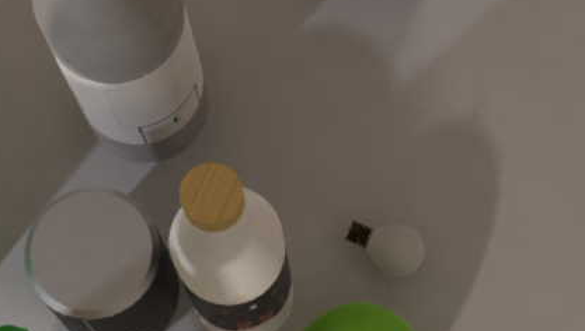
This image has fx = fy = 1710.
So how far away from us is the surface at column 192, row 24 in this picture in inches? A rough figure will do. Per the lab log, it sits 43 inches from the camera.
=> 43
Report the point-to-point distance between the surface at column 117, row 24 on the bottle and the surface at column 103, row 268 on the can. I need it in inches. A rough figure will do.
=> 6
